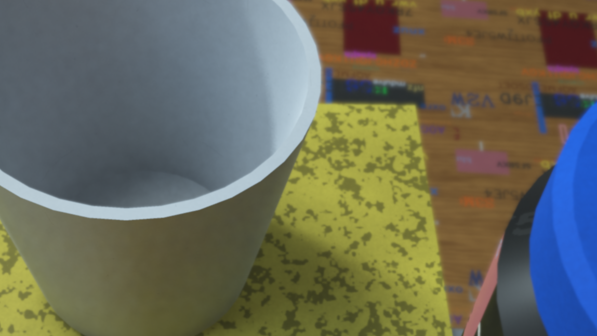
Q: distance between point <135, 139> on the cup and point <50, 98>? ~33 mm
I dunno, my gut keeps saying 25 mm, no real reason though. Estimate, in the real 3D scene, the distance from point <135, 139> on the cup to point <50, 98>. ~33 mm
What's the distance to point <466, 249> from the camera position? ~1174 mm
